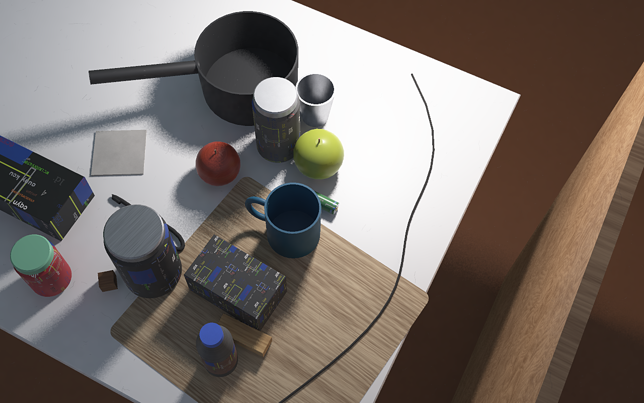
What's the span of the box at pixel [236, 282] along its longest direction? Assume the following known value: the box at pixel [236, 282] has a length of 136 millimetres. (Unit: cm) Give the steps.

Physical size = 13.6 cm (your figure)
There's nothing to calculate: the length is 13.6 cm.
